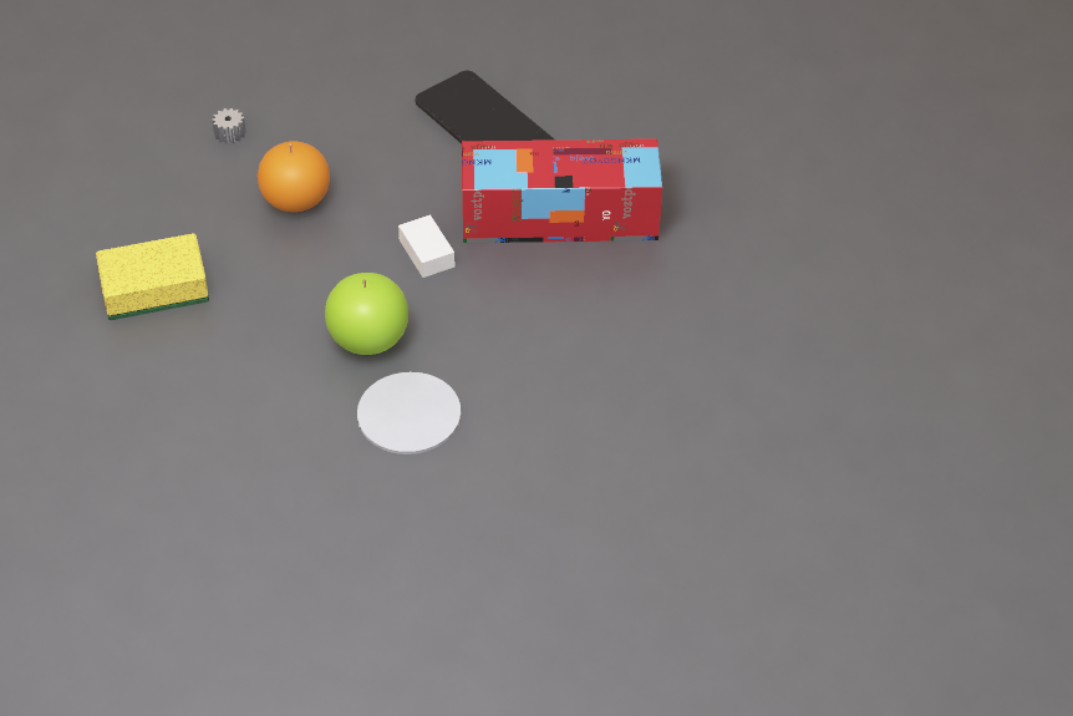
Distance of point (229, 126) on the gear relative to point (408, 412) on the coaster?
As the crow flies, point (408, 412) on the coaster to point (229, 126) on the gear is 43 cm.

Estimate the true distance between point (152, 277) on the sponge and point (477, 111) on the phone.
The straight-line distance between point (152, 277) on the sponge and point (477, 111) on the phone is 41 cm.

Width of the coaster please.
Measured across, the coaster comes to 9 cm.

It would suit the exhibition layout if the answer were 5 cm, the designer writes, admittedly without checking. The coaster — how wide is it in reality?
The width of the coaster is 9 cm.

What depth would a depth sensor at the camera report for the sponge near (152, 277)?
Measured from the camera, the sponge near (152, 277) is 188 cm away.

